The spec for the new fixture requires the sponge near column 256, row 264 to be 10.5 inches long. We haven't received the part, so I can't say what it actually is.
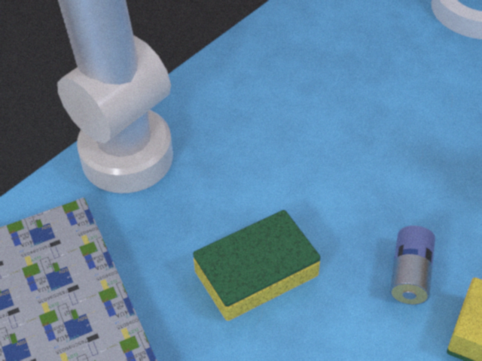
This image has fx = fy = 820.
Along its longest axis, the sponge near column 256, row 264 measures 3.8 inches.
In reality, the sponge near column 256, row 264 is 2.6 inches wide.
